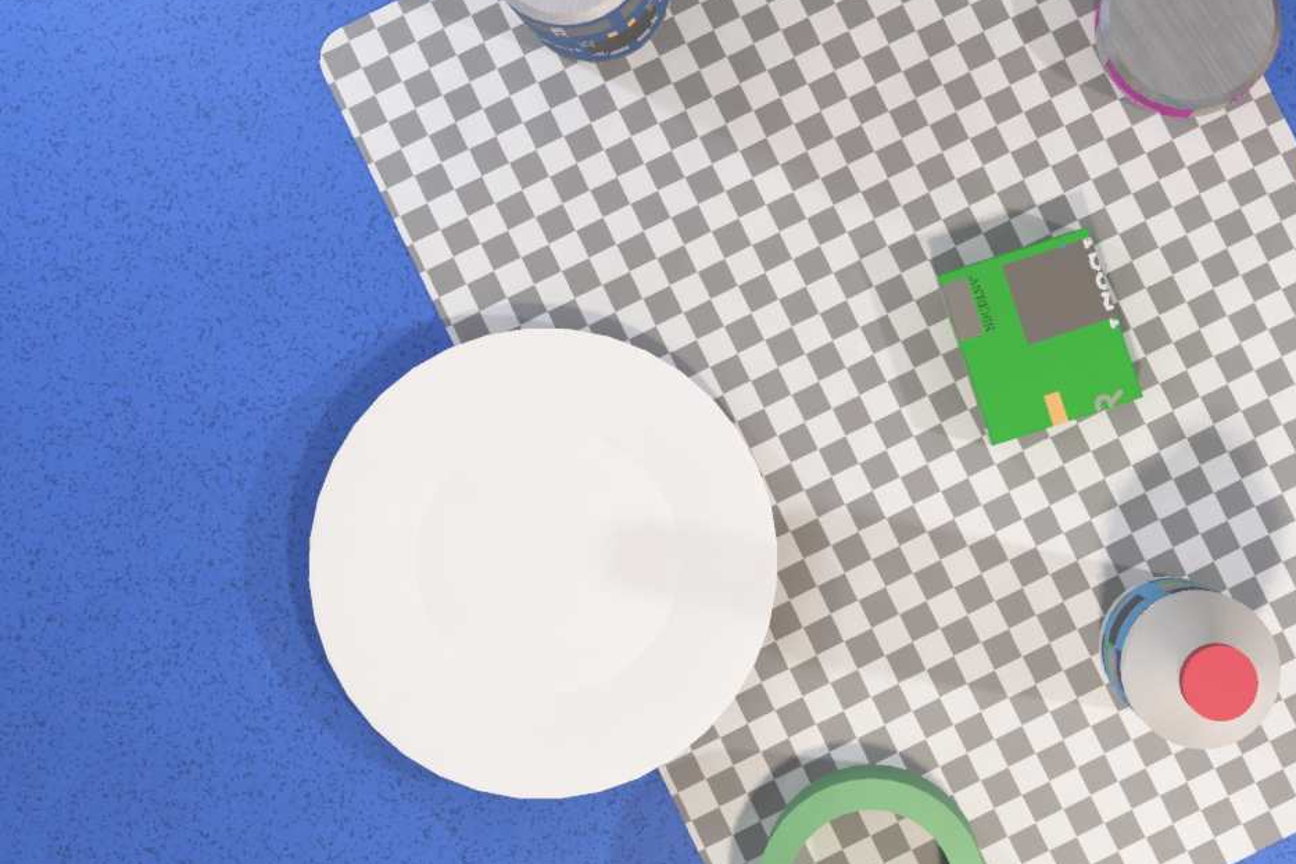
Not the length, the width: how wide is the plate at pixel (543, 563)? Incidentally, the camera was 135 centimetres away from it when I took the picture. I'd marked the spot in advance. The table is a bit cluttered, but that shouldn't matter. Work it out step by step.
Distance ≈ 135.0 cm (as stated)
Opposite edges: (310, 563), (776, 563)
Size in pixels = 776 − 310 = 466 px
Focal length ≈ 2330 px
Actual size = distance × size in pixels ÷ focal length = 135.0 × 466 ÷ 2330 = 27.0 cm
